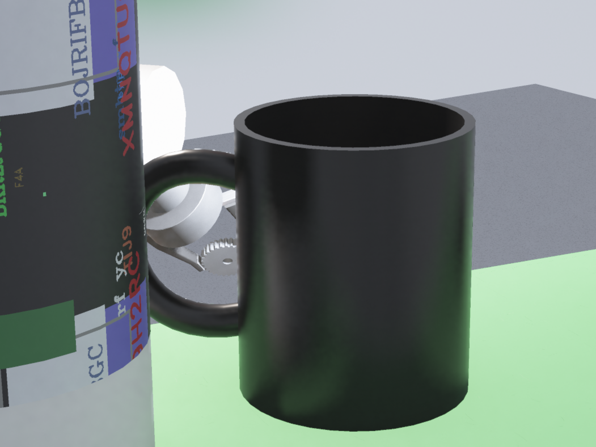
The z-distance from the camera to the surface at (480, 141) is 6.091 m.
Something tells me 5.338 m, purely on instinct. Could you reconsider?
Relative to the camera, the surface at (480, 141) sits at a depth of 6.091 m.
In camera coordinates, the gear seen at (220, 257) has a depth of 1.511 m.
